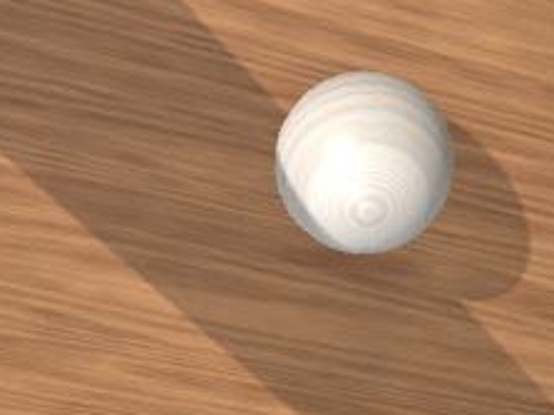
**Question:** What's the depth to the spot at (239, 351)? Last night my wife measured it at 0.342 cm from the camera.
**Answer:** About 0.342 m, going by the photo. Is 0.342 cm a typo?

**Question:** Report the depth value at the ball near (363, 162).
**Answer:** 0.232 m

